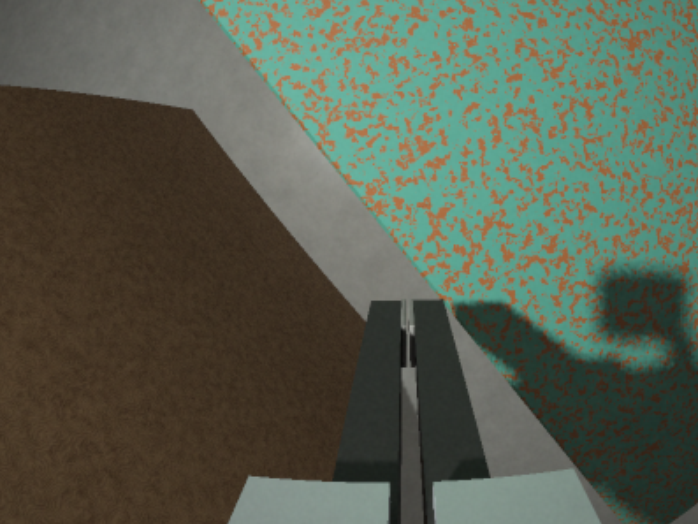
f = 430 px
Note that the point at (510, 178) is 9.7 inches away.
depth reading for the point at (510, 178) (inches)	9.7
